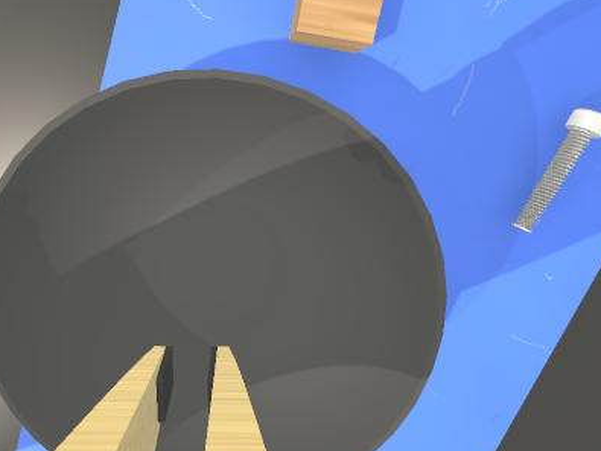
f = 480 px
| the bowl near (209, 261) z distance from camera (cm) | 24 |
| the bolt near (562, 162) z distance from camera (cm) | 25 |
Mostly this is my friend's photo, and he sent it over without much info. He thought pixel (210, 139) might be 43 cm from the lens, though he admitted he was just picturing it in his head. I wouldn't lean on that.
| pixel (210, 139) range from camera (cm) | 21 |
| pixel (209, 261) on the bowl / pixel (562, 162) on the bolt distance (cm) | 18 |
